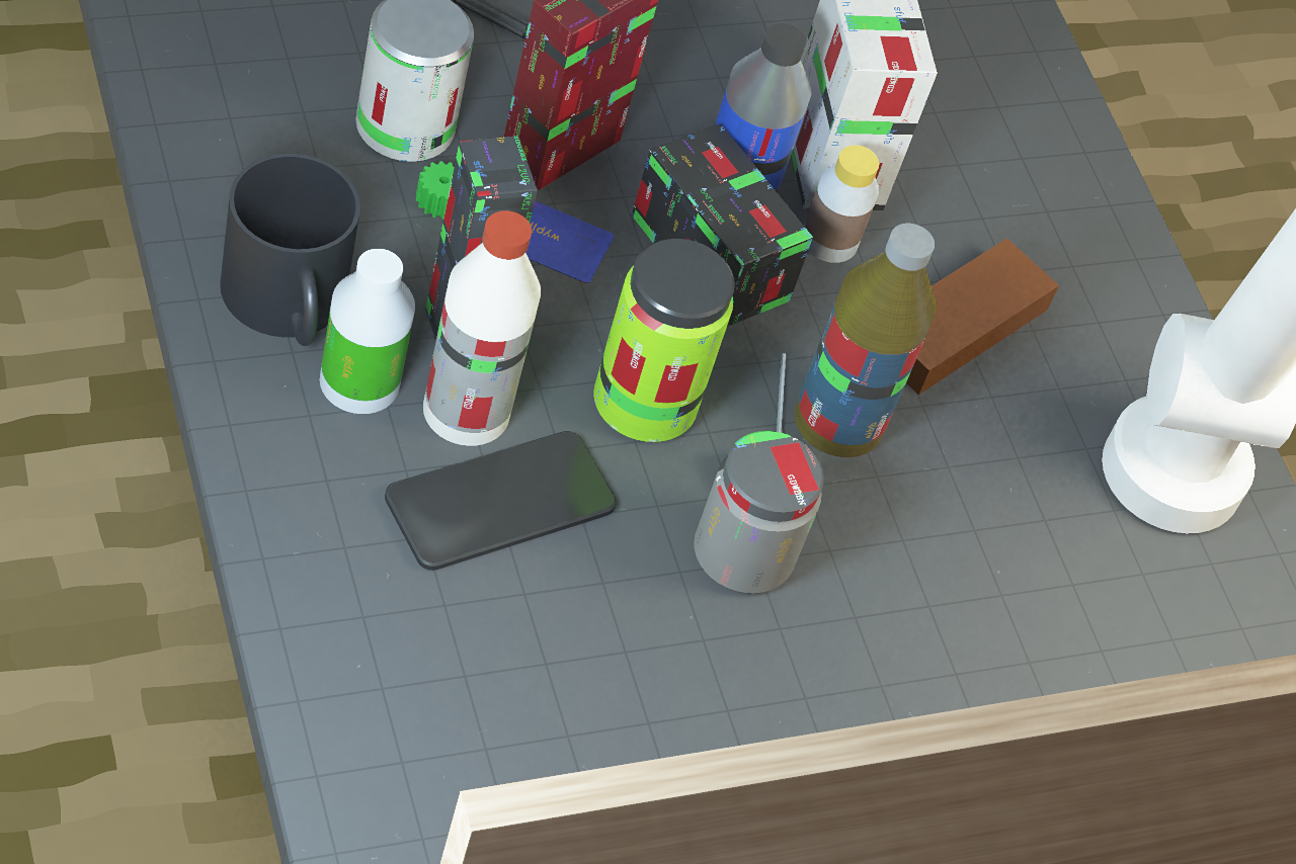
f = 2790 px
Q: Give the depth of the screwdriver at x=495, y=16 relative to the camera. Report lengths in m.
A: Approximately 2.15 m
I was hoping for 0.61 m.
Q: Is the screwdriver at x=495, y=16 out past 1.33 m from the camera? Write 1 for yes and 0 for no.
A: 1
